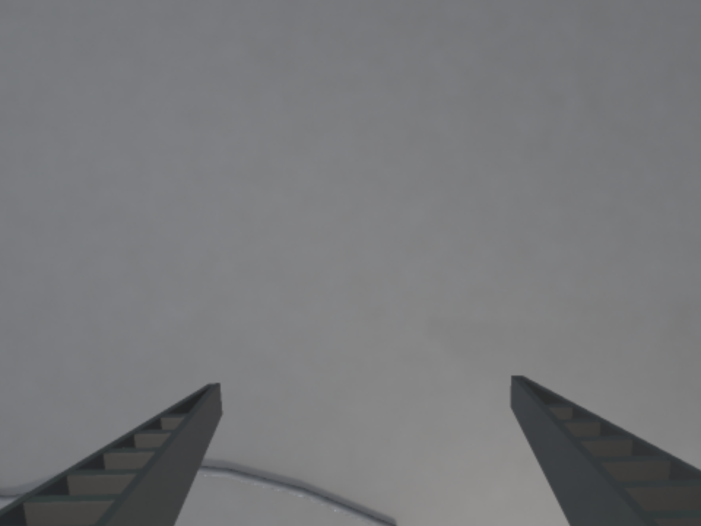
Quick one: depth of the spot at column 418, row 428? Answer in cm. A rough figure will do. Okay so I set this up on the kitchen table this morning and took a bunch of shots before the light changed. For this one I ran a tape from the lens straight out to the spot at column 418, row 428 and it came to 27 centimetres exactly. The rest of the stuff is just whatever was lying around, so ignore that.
27 centimetres
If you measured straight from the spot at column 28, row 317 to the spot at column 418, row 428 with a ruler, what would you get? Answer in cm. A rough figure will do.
20 centimetres
